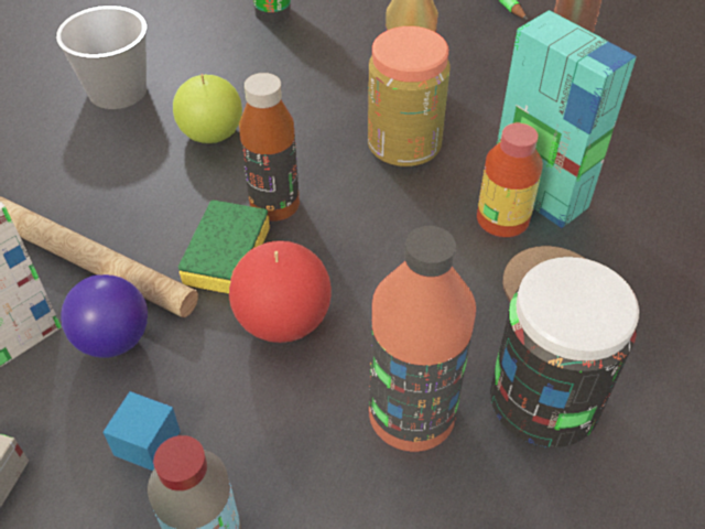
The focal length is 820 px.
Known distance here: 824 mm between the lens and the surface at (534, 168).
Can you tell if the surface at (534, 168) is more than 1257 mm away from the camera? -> No.
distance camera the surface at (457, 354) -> About 621 mm.
